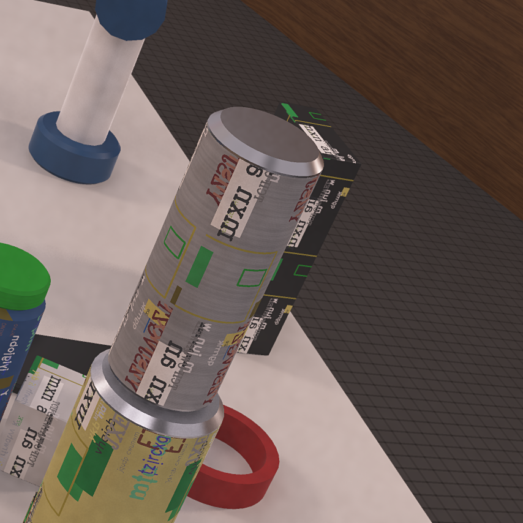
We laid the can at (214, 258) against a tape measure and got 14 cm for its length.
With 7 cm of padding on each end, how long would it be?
28 cm
